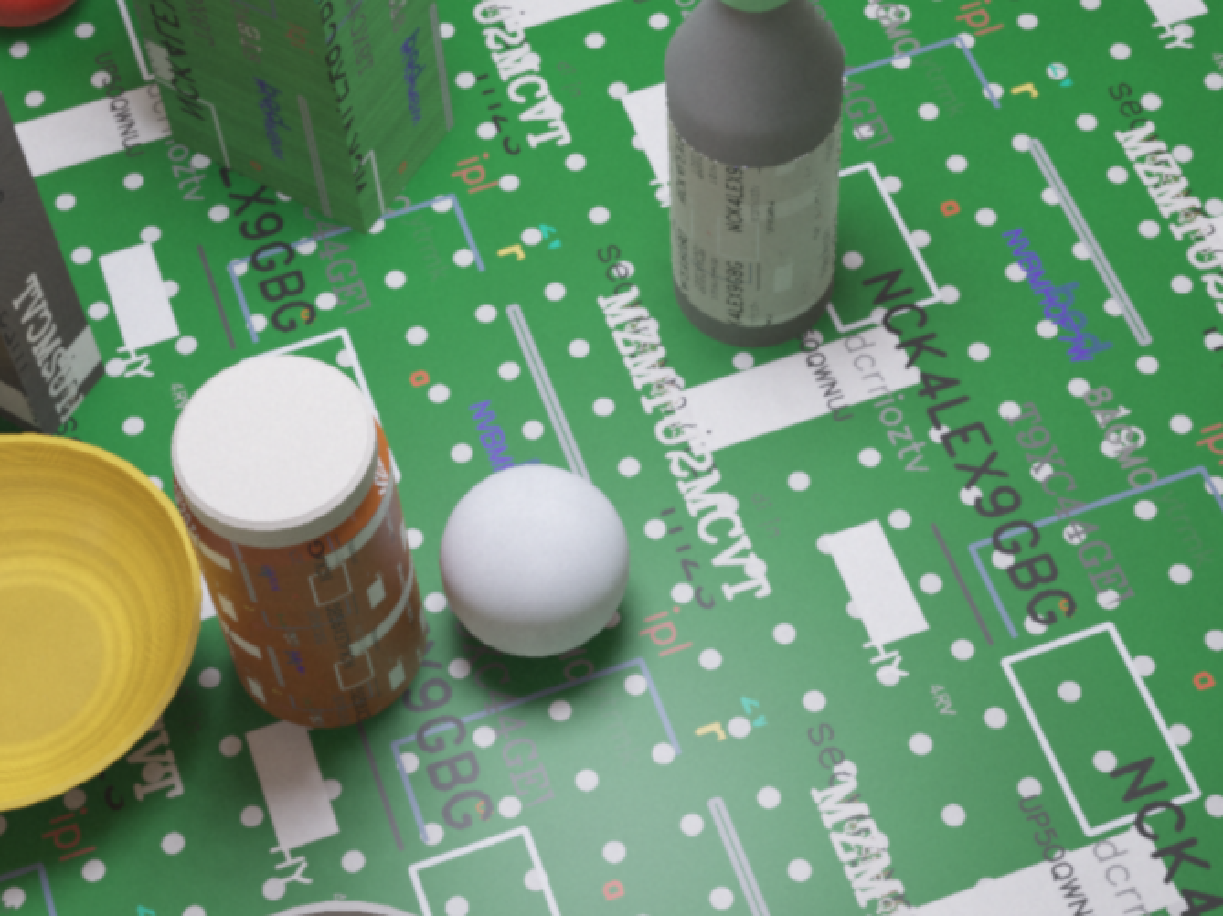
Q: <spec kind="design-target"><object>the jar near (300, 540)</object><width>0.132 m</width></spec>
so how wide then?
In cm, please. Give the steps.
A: Distance ≈ 84.6 cm
Opposite edges: (204, 574), (402, 508)
Size in pixels = √((402 - 204)² + (574 - 508)²) = 209 px
Focal length ≈ 2660 px
Physical size = distance × size in pixels / focal length = 84.6 × 209 / 2660 = 6.6 cm
